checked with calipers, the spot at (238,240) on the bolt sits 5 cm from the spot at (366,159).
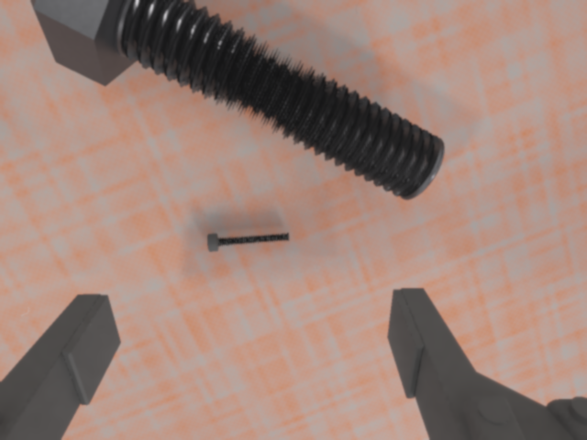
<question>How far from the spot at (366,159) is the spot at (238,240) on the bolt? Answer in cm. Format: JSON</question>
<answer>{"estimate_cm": 5}</answer>
